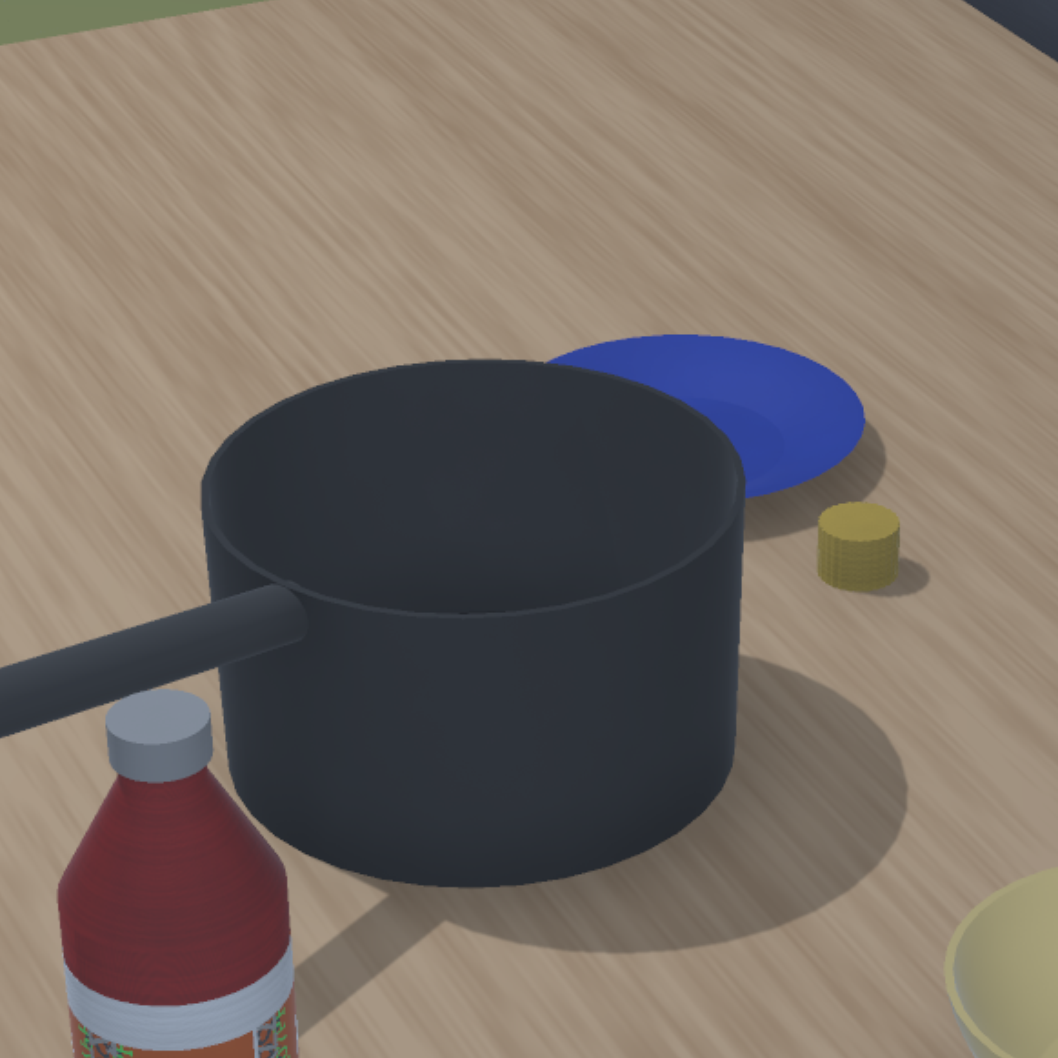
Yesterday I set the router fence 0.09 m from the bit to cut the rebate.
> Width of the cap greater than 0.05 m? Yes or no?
no
